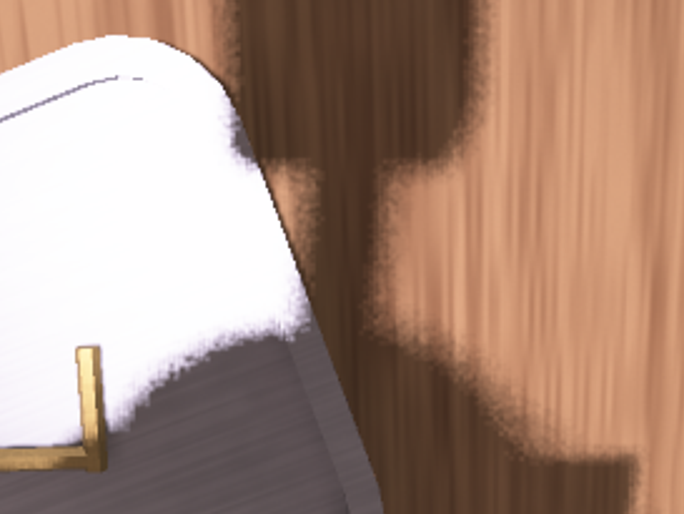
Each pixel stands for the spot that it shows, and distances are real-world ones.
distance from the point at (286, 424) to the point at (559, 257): 6.3 cm
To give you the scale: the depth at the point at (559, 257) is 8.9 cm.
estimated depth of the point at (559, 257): 8.9 cm
